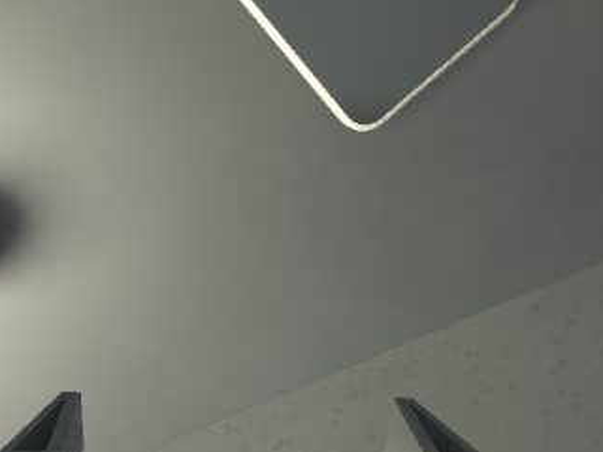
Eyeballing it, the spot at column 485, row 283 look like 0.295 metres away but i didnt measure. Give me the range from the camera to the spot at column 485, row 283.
Approximately 0.245 metres

